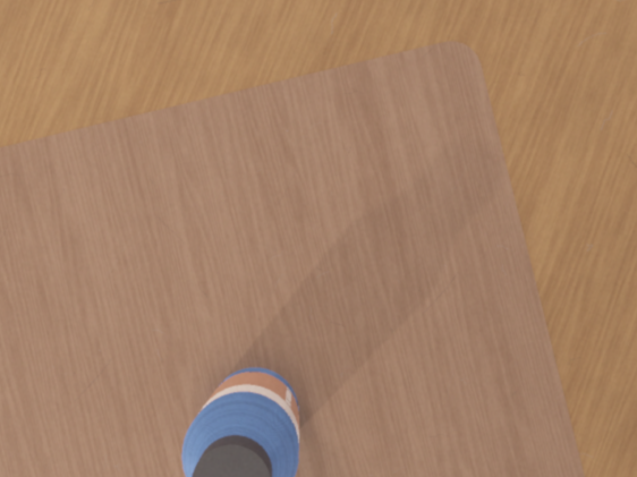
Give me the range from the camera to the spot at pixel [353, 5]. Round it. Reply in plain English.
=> Somewhere near 34 centimeters.
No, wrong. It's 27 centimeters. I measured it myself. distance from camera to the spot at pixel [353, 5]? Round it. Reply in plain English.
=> 27 centimeters from the camera.
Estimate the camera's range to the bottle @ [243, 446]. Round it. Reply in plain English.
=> 17 centimeters from the camera.
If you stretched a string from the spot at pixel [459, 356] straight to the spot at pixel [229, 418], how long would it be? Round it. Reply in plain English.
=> It comes to 12 centimeters.
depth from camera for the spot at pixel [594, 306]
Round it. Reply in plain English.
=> It's 26 centimeters away.
